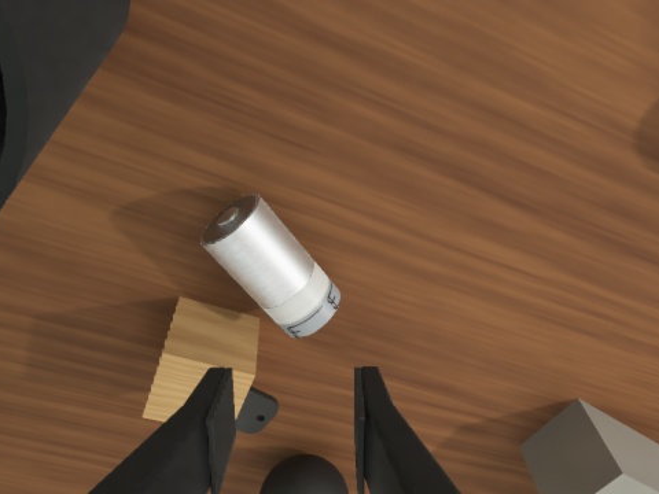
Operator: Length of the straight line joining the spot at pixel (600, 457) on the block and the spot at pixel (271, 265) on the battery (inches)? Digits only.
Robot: 7
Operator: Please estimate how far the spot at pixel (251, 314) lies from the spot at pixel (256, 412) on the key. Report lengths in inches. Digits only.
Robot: 2
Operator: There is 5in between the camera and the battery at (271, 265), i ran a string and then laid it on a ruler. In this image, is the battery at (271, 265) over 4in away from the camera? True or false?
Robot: True.
